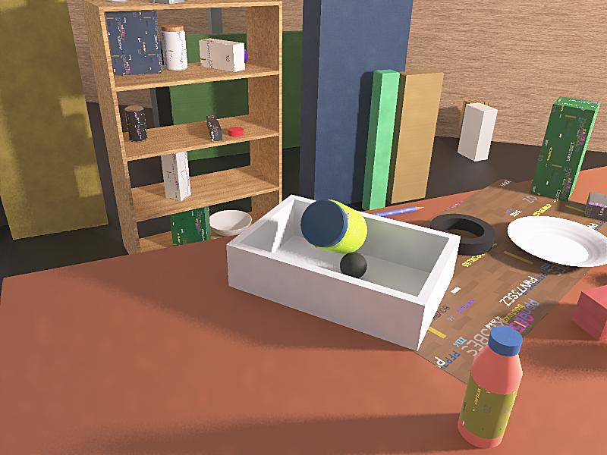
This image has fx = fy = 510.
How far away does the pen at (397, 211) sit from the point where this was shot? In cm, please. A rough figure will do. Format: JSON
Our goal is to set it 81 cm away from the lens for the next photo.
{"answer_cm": 101}
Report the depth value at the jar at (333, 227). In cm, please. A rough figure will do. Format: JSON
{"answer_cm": 72}
